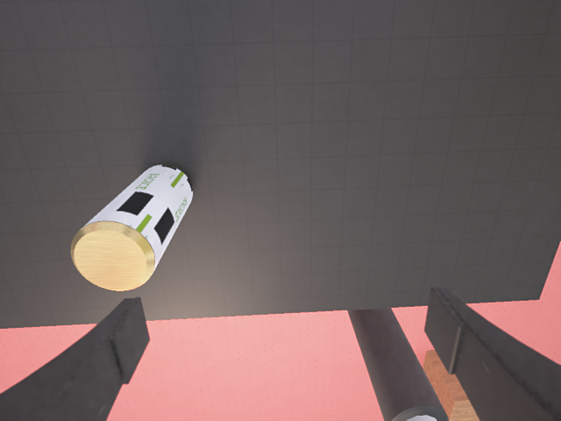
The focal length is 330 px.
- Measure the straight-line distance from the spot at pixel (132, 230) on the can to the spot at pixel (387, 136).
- Close to 244 mm.
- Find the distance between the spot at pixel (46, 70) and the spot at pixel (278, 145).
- Just about 212 mm.
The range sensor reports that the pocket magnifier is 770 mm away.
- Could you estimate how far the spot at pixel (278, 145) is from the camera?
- I'd say 320 mm.
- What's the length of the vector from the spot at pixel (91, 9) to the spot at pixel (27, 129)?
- About 125 mm apart.
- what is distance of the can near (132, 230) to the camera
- Maybe 207 mm.
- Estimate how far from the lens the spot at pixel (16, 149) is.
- 311 mm or so.
